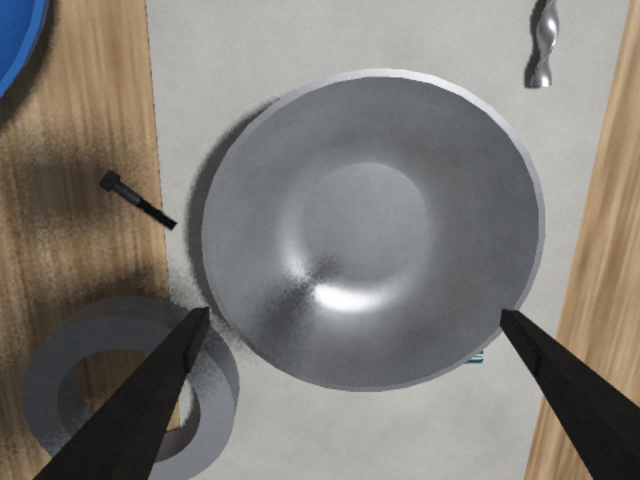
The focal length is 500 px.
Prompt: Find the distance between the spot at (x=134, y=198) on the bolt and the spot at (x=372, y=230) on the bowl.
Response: 4.7 in

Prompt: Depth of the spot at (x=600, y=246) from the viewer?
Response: 10.7 in

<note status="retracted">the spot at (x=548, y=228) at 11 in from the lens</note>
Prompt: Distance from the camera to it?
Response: 10.4 in

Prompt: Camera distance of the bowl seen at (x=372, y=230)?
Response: 10.1 in

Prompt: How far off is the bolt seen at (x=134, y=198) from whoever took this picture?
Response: 9.6 in

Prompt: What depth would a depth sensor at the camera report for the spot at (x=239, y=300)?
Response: 9.4 in

